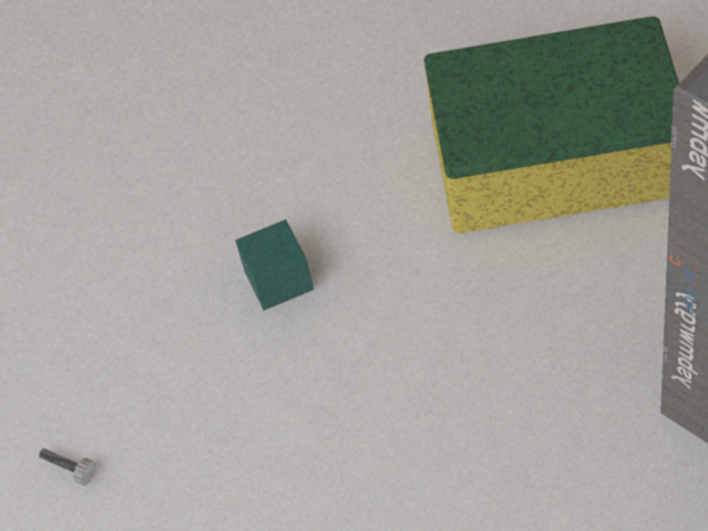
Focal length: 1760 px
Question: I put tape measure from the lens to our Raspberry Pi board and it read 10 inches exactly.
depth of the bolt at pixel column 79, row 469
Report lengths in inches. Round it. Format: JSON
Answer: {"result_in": 25}

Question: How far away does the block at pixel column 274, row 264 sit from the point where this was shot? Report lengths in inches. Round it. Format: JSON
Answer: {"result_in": 26}

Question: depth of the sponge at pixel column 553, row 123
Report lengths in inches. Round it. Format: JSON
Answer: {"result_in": 26}

